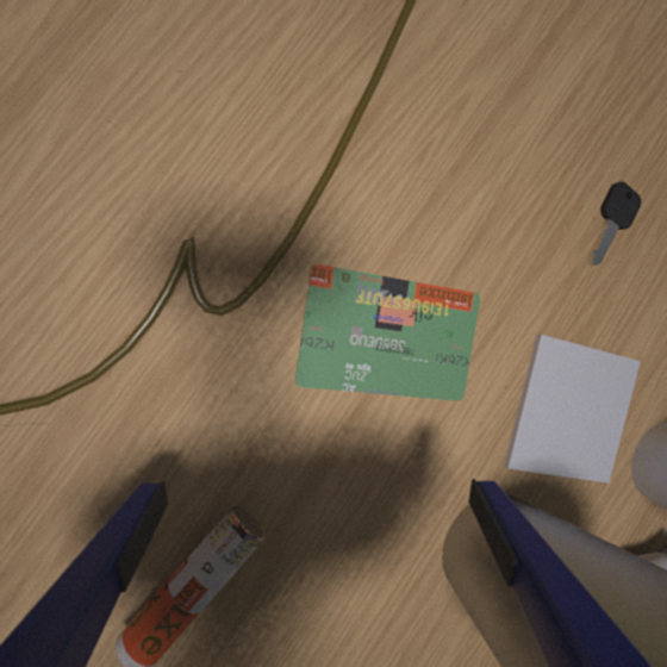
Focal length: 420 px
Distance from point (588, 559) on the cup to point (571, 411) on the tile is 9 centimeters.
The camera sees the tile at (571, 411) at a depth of 23 centimeters.
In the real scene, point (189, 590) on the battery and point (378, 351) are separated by 13 centimeters, point to point.
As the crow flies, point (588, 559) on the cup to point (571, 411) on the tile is 9 centimeters.
